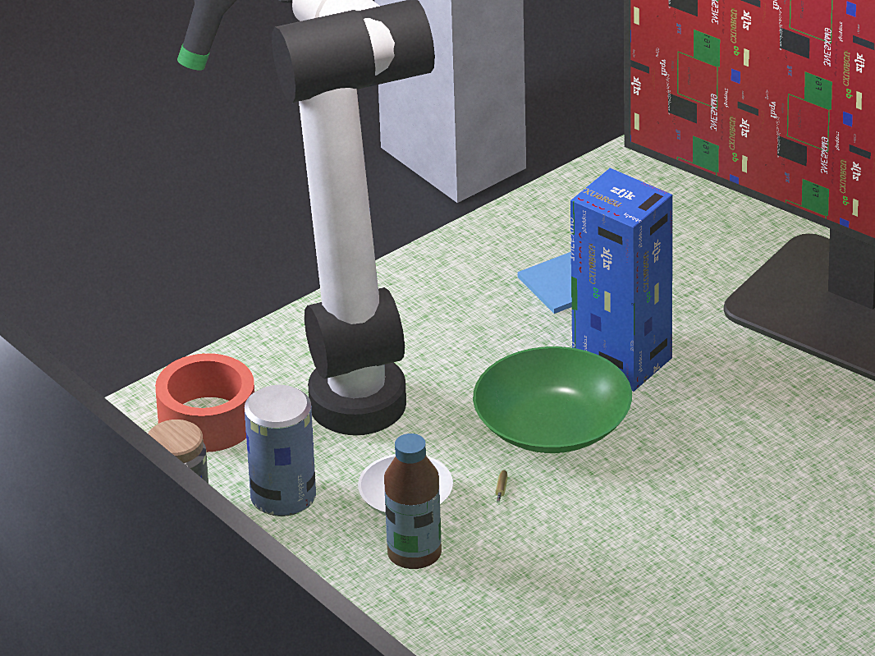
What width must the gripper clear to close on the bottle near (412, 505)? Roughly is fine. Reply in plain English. About 5 centimeters across.
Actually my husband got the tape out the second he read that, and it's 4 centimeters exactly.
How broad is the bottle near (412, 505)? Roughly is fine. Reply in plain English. That's given as 4 centimeters.
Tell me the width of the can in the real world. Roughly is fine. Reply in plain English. 5 centimeters wide.
